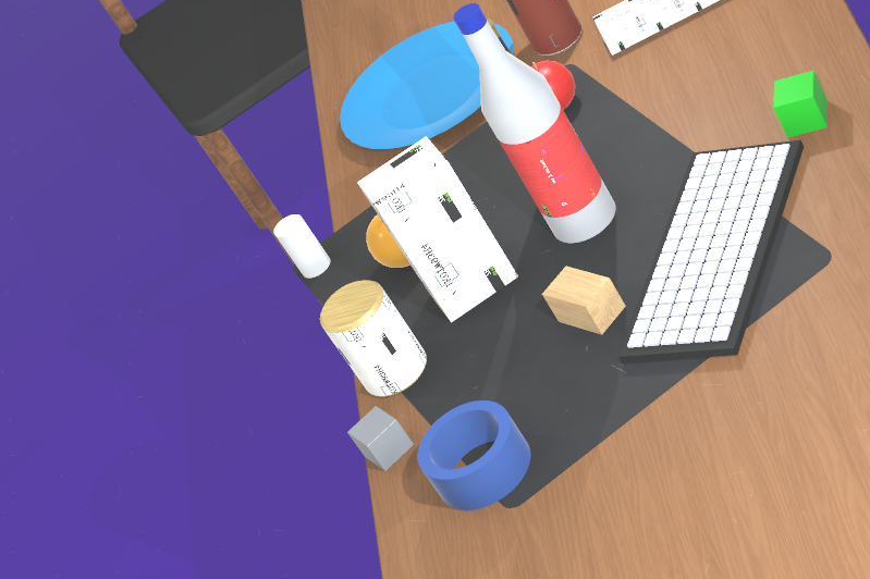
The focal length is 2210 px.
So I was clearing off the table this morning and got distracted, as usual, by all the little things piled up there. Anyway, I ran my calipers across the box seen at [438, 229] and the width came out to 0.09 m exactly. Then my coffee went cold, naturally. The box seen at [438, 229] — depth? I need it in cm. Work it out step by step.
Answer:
Real size = 9.0 cm (as stated)
Opposite edges: (403, 252), (474, 205)
Apparent size = sqrt((474 - 403)**2 + (252 - 205)**2) = 85 px
Distance from the camera = focal length * real size / apparent size = 2210 * 9.0 / 85 = 234.0 cm
